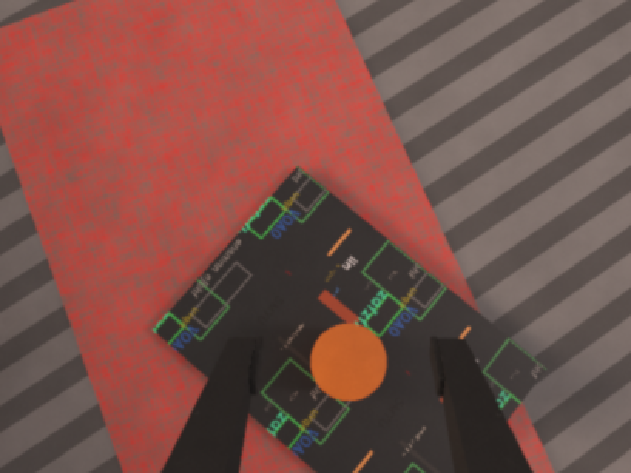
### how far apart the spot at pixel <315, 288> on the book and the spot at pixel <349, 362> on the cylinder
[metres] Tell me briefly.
The distance is about 0.1 m.

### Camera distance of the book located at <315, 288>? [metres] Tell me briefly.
The book located at <315, 288> sits about 0.44 m away.

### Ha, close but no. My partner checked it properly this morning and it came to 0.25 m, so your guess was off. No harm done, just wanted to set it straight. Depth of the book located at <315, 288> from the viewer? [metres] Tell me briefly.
From what you told me, 0.25 m.

